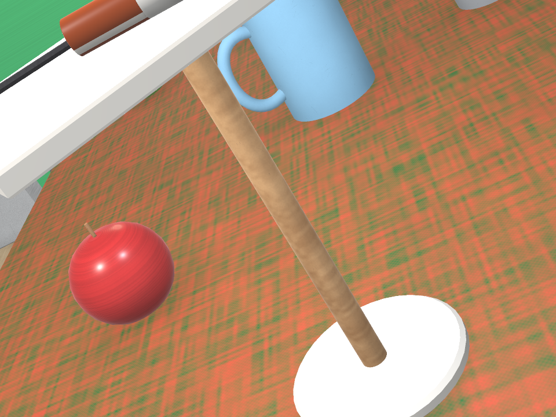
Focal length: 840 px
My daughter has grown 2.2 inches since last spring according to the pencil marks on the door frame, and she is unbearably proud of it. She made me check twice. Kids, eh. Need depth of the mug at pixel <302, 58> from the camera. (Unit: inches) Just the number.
24.7
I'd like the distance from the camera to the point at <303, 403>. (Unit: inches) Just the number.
14.8
